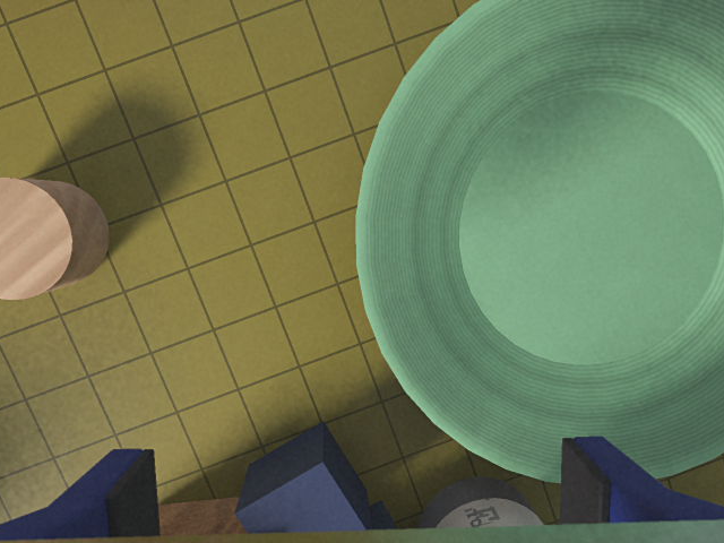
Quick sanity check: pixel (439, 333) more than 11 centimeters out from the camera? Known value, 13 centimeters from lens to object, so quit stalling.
yes
